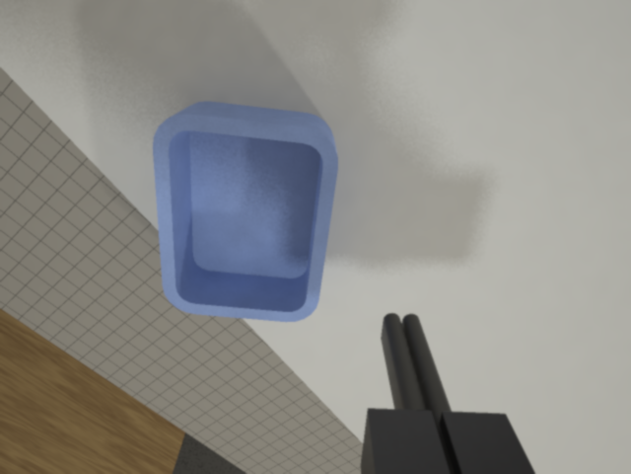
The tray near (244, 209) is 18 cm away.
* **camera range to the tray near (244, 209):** 18 cm
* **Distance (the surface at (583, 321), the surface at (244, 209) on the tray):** 18.8 cm
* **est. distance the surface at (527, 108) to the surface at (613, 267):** 9.8 cm
